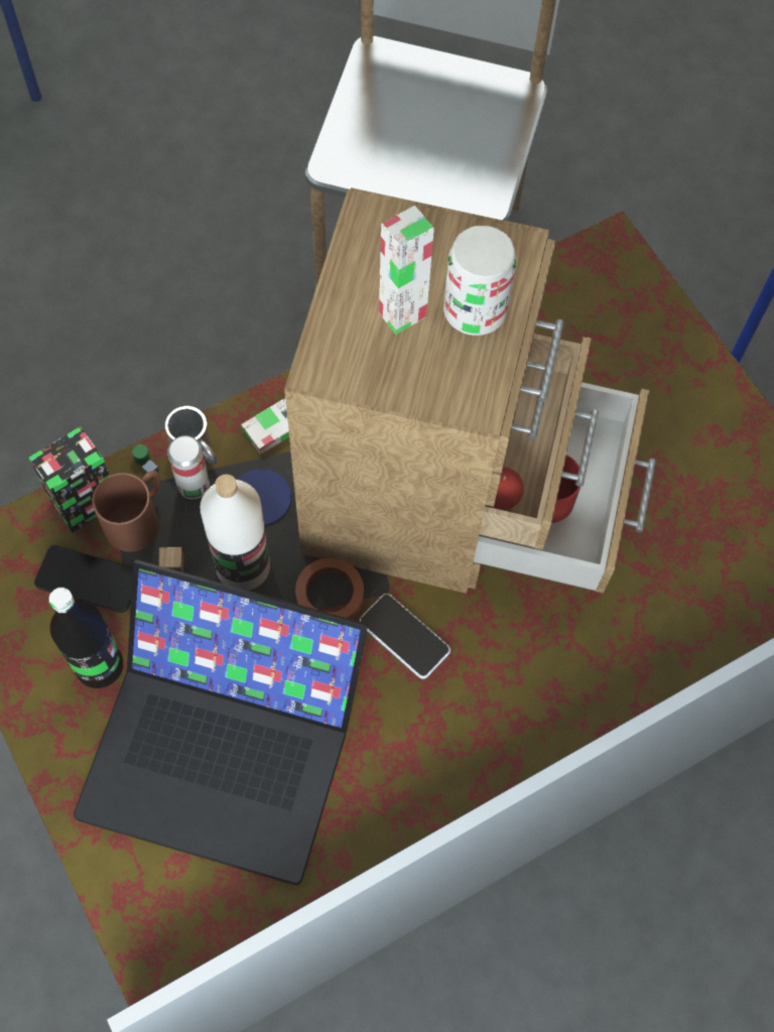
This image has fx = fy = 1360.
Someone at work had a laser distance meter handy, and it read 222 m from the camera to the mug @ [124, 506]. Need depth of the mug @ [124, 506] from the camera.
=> It looks closer to 222 centimetres, so I'd double-check that 222 m.
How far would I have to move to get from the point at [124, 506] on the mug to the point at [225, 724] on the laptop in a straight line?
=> 41 centimetres
